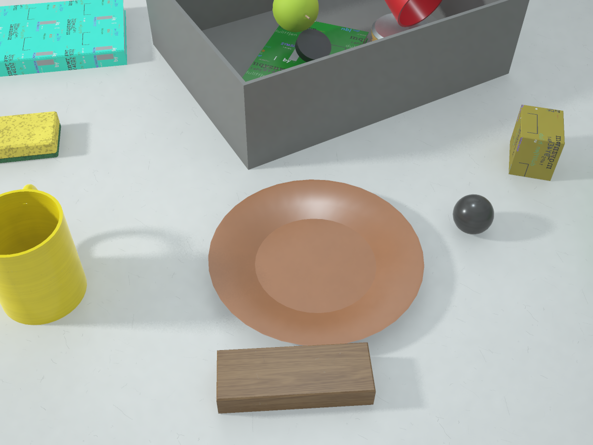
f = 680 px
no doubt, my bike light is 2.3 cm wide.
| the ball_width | 4.2 cm |
